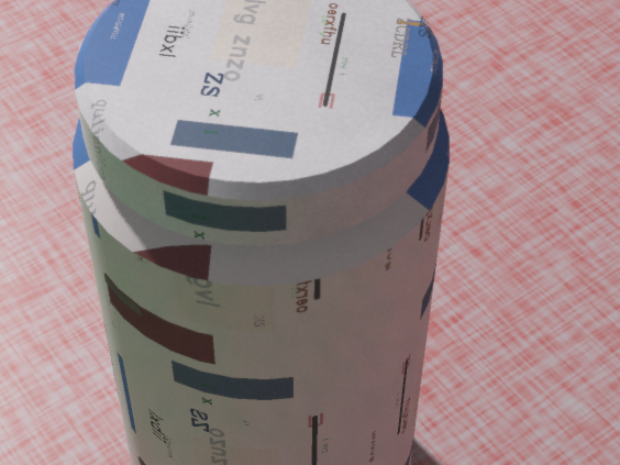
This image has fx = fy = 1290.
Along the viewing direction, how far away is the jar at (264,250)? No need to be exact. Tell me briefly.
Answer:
22 centimeters from the camera.
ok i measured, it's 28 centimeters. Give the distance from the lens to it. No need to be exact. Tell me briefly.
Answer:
Depth: 28 centimeters.
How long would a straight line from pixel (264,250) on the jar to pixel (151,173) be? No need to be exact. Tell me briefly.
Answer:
3 centimeters
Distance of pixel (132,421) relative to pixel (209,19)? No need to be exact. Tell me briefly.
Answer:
I get 12 centimeters.
